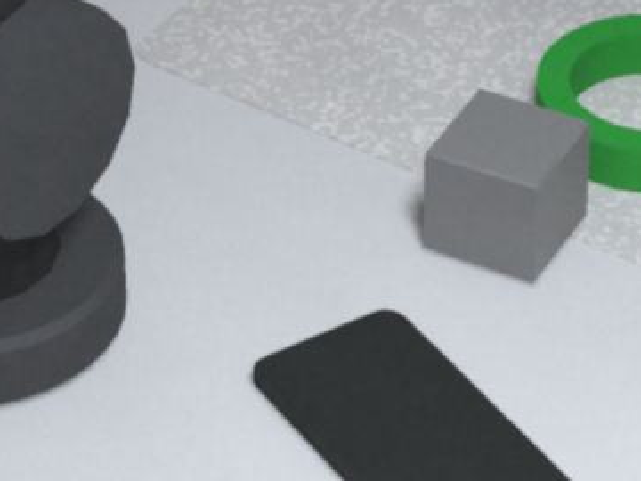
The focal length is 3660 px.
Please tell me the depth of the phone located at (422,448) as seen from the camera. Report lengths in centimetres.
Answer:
150 cm
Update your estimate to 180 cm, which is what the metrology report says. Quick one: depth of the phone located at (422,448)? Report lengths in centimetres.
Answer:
180 cm
